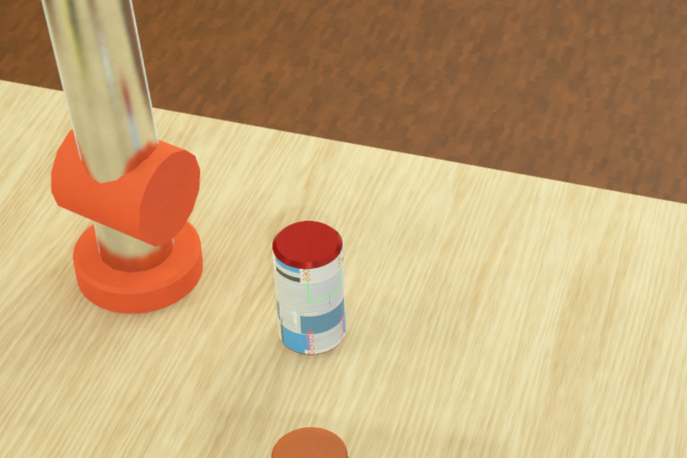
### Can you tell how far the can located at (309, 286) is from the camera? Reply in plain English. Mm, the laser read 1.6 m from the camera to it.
Relative to the camera, the can located at (309, 286) sits at a depth of 1.6 m.

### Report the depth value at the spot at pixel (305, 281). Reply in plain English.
Along the camera's viewing axis, the spot at pixel (305, 281) is 1.6 m out.

